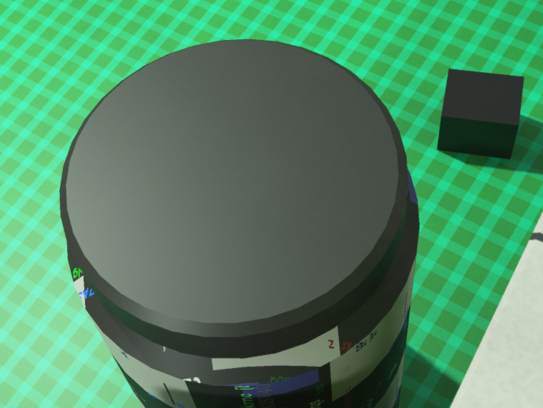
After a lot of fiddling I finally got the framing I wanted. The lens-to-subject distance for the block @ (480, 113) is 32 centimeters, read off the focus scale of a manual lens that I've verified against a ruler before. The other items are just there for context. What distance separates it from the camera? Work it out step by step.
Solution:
Distance = 32.0 cm (from the question)
Answer: 32.0 cm
